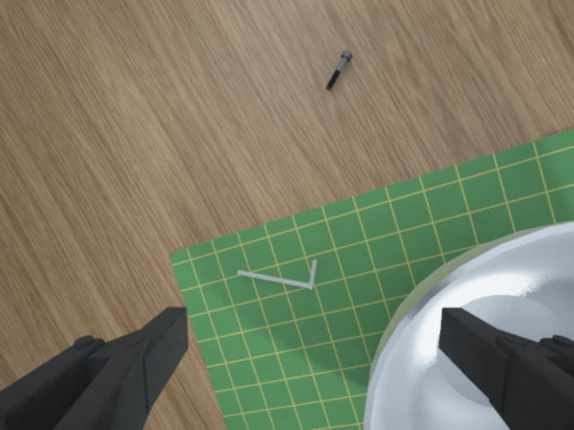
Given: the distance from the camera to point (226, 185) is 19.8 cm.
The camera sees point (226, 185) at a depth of 19.8 cm.
